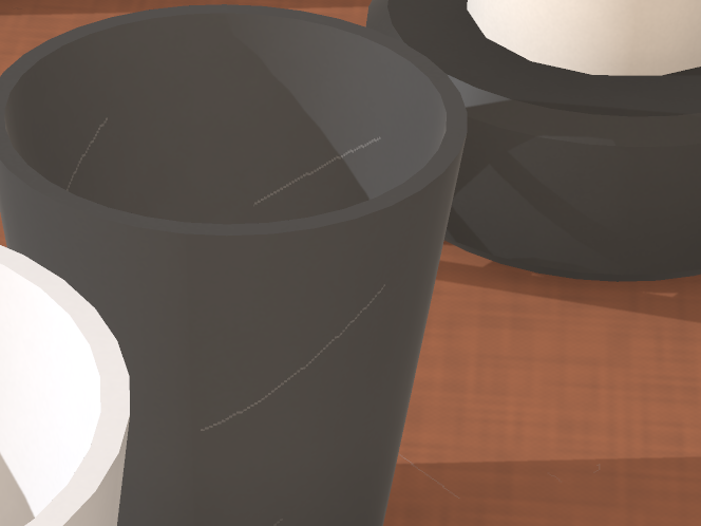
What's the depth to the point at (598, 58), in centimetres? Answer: About 50.4 centimeters
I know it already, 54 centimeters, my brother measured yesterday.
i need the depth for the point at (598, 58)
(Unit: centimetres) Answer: 54 centimeters
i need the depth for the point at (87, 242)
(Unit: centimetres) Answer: About 39.6 centimeters
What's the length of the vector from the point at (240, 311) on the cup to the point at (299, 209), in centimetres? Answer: About 6.6 centimeters
